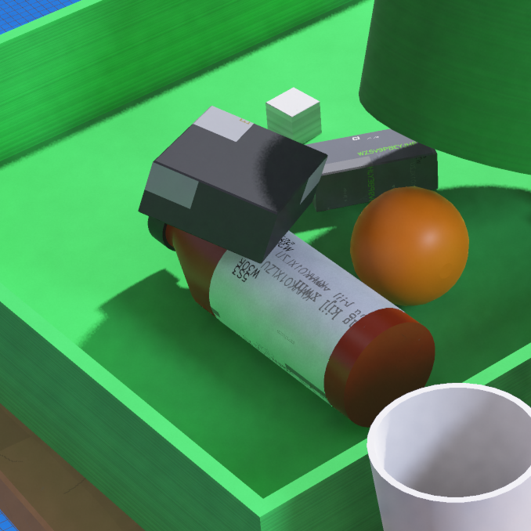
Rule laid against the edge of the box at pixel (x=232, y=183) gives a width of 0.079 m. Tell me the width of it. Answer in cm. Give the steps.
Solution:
True size = 7.9 cm (your figure)
There's nothing to calculate: the width is 7.9 cm.
